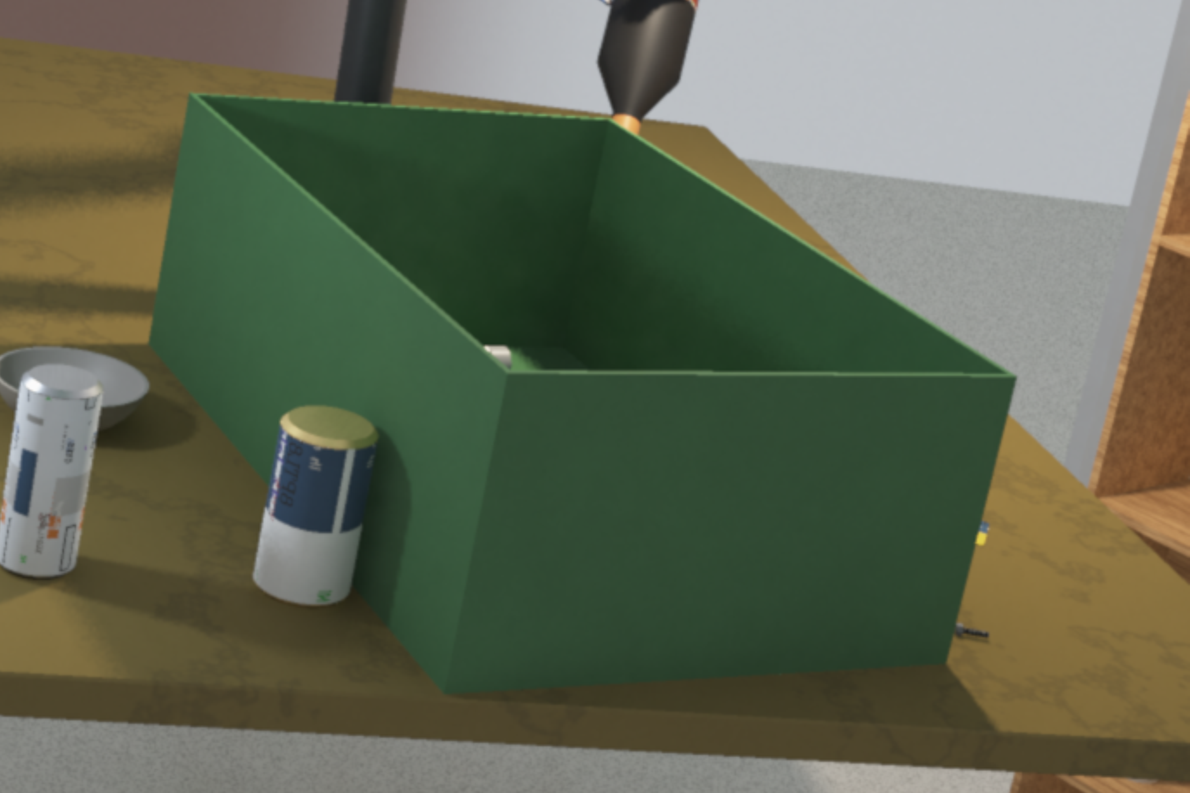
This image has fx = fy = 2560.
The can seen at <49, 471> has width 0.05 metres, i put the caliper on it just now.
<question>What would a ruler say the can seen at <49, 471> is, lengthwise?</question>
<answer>roughly 0.14 metres</answer>
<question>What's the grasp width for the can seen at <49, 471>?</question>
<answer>0.05 metres</answer>
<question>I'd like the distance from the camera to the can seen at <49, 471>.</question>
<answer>roughly 1.65 metres</answer>
